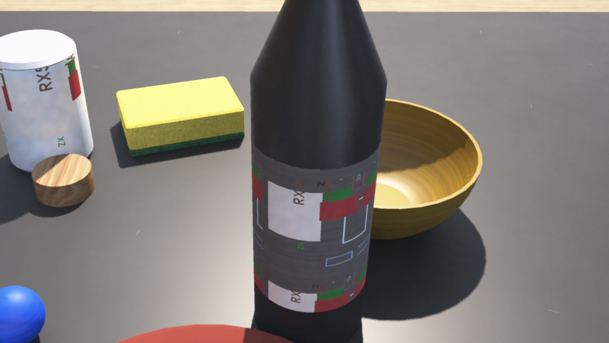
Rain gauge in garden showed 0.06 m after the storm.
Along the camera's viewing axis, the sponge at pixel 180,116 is 0.63 m out.
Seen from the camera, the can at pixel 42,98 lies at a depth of 0.56 m.
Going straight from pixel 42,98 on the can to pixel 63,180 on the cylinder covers 0.07 m.
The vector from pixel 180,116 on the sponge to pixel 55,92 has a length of 0.11 m.
